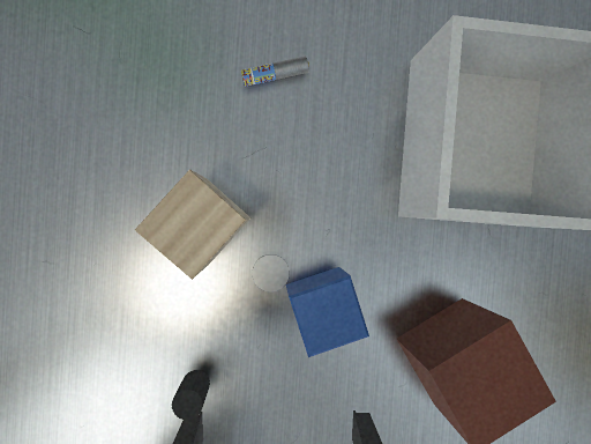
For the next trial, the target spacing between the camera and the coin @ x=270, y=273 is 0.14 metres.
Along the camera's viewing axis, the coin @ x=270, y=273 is 0.261 metres out.
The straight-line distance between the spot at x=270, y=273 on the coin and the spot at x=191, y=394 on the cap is 0.088 metres.
